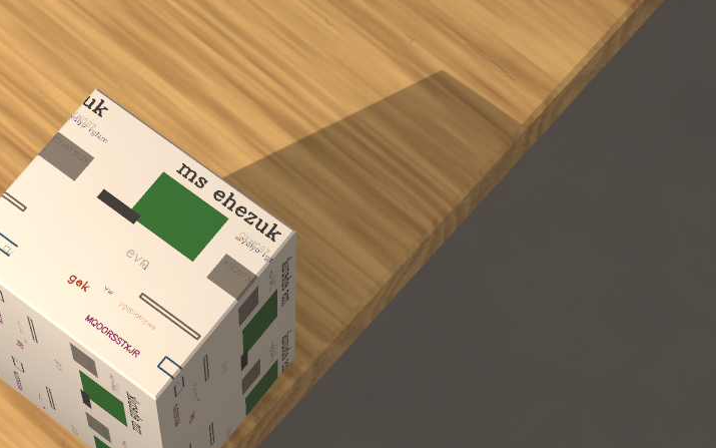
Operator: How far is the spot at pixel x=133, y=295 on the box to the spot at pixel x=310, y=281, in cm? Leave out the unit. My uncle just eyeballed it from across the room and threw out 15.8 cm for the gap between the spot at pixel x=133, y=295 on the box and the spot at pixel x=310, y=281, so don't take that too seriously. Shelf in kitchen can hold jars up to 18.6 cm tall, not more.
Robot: 13.7
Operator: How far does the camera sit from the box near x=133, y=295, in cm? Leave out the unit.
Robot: 77.1
